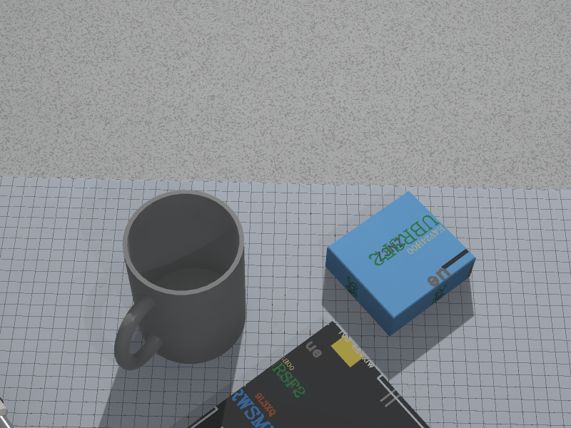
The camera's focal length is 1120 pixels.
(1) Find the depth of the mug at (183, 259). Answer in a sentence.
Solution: The distance from the camera to the mug at (183, 259) is 809 mm.
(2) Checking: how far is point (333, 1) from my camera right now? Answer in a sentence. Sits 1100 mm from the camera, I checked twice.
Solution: Point (333, 1) is at a depth of 1100 mm.
